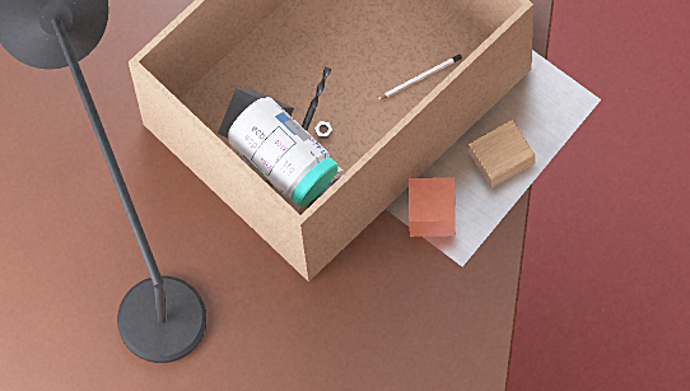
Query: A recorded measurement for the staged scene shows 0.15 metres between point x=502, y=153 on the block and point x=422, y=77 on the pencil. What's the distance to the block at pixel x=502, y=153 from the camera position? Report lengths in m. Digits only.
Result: 4.79
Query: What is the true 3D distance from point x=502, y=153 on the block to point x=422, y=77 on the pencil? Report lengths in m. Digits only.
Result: 0.15
